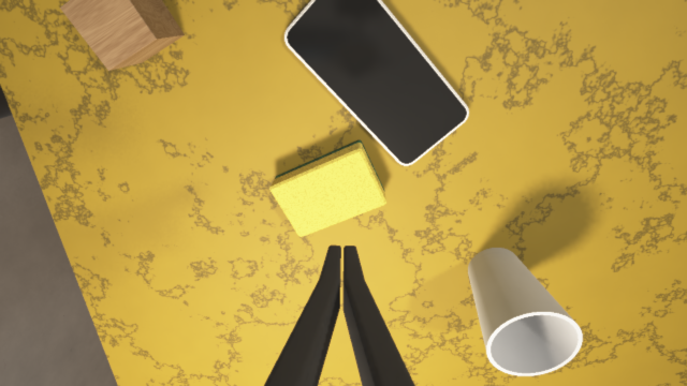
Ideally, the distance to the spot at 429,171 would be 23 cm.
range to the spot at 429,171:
31.8 cm
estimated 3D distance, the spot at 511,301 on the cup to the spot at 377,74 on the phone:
20.5 cm
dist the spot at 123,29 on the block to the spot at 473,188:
29.5 cm
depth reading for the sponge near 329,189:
30.2 cm
